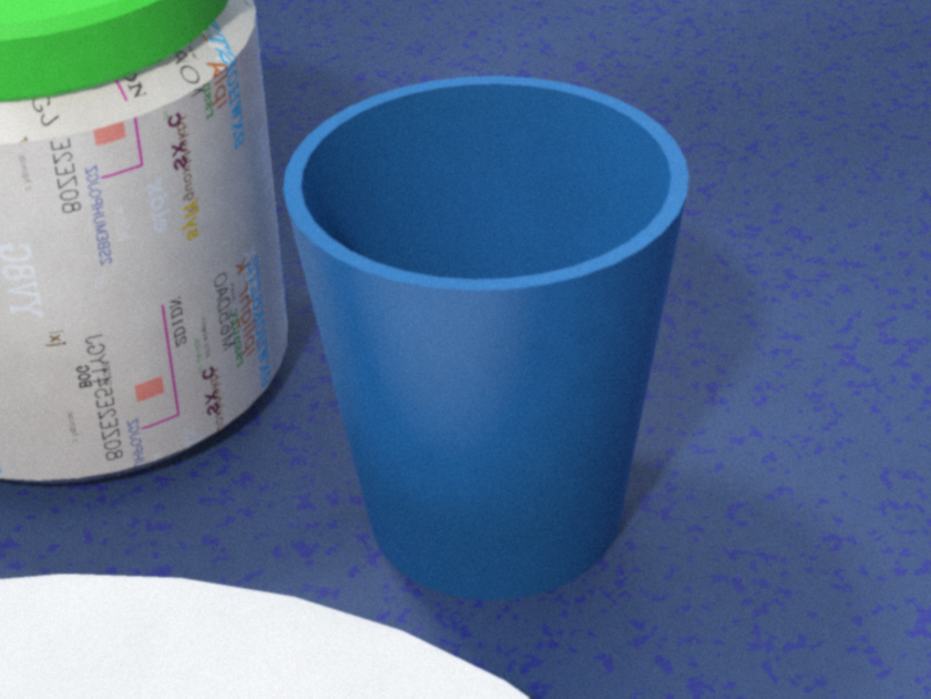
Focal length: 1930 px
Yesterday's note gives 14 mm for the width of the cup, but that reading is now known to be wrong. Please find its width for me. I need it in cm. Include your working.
Distance from the camera ~ 33.3 cm
Edge pixels: (331, 377), (667, 288)
Apparent size = sqrt((667 - 331)**2 + (377 - 288)**2) = 348 px
Real size = distance from the camera * apparent size / focal length = 33.3 * 348 / 1930 = 6.0 cm
